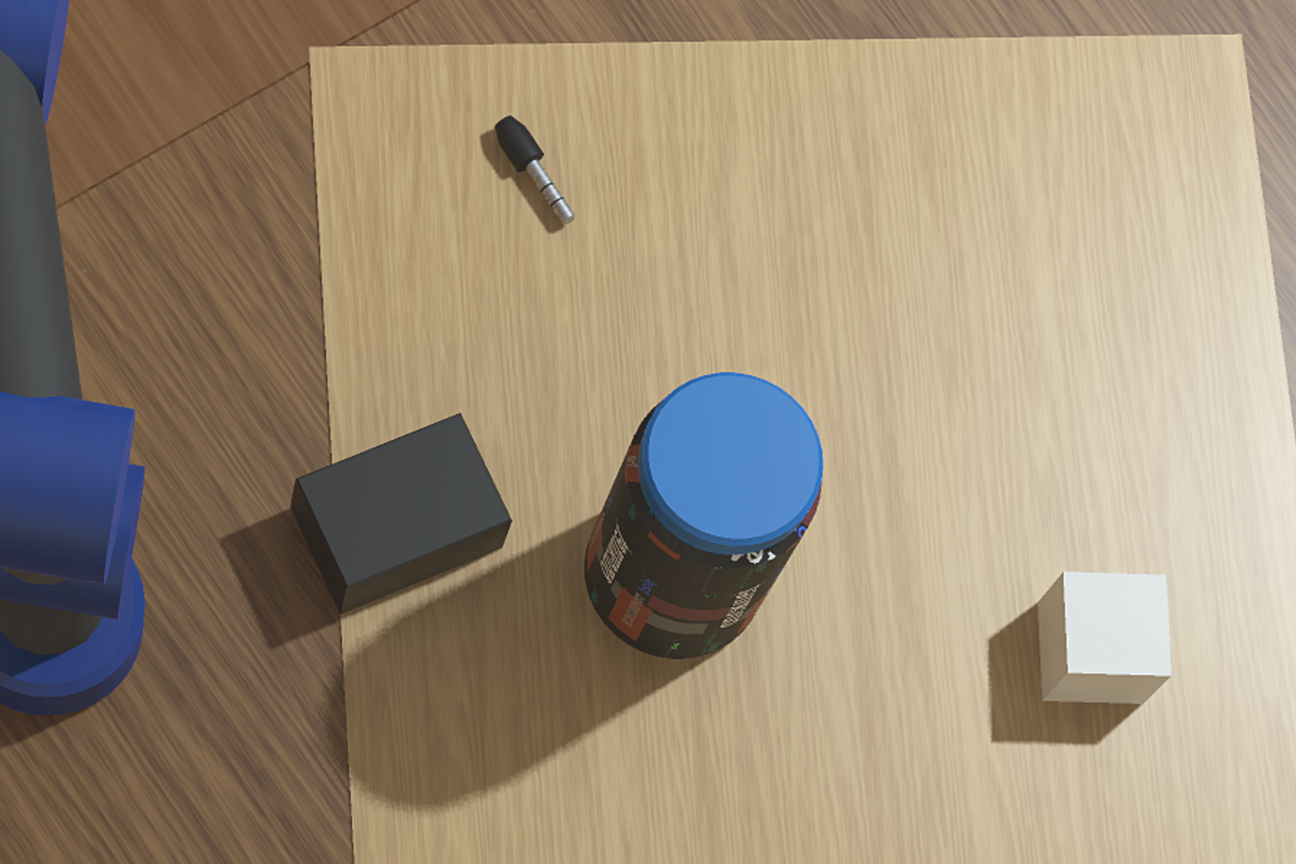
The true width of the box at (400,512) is 0.08 m.
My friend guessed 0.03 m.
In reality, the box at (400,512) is 0.08 m wide.
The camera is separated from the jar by 1.39 m.
